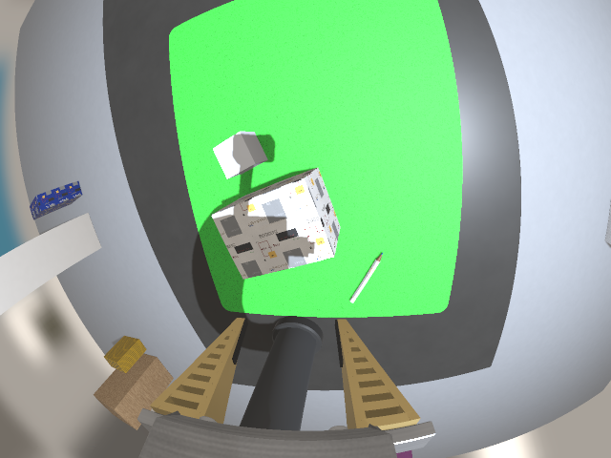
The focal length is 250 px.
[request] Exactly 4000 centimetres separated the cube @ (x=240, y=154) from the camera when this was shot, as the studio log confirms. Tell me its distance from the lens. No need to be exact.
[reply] About 27 centimetres, going by the photo. Is 4000 centimetres a typo?
